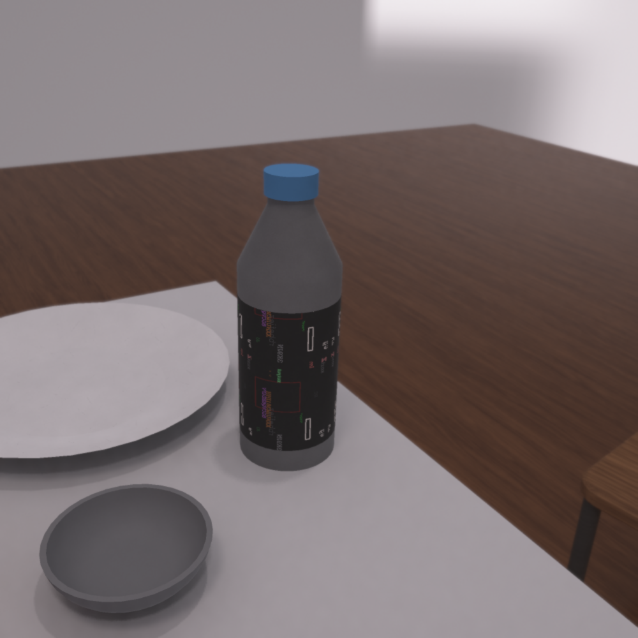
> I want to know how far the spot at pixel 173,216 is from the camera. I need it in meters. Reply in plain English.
It's about 3.615m away.
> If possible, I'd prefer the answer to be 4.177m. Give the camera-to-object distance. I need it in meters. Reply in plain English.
Around 3.615m.
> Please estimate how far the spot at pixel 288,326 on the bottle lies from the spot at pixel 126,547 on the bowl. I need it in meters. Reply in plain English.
About 0.143m apart.
